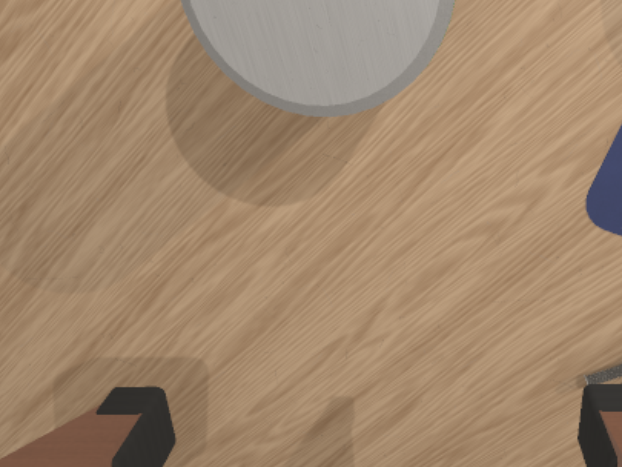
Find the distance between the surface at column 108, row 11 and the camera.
290 mm.

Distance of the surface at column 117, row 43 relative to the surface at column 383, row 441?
248 mm.

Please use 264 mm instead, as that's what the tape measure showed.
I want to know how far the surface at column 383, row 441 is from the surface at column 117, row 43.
264 mm.

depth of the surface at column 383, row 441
381 mm.

